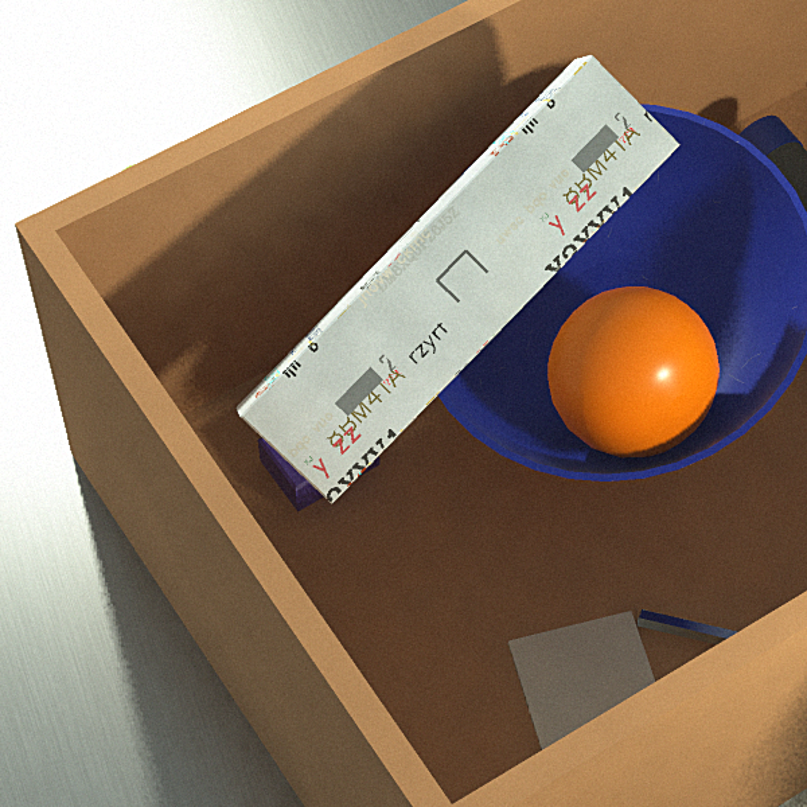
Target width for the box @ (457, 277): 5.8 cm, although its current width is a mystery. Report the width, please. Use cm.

5.1 cm

